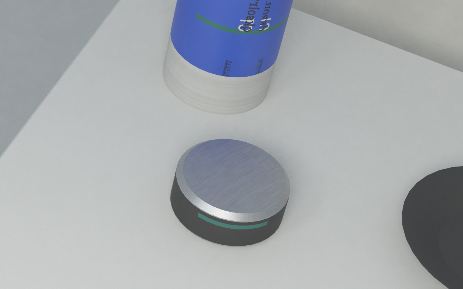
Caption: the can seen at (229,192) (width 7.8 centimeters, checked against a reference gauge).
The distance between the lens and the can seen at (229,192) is 98.4 centimeters.
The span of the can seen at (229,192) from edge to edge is 7.8 centimeters.
